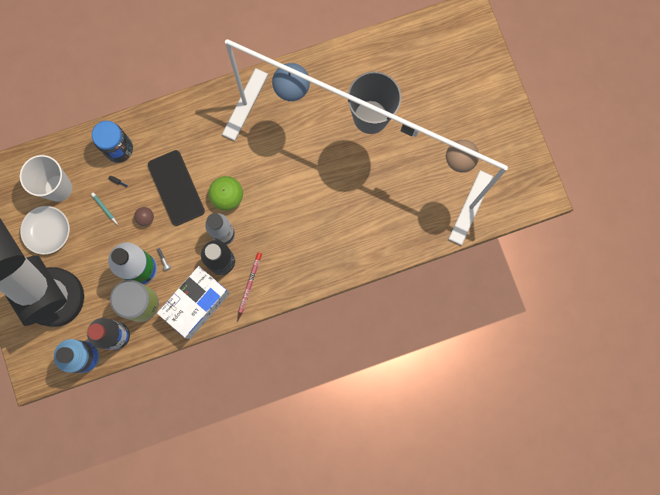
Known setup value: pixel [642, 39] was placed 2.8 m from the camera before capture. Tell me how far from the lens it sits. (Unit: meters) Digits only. 2.8
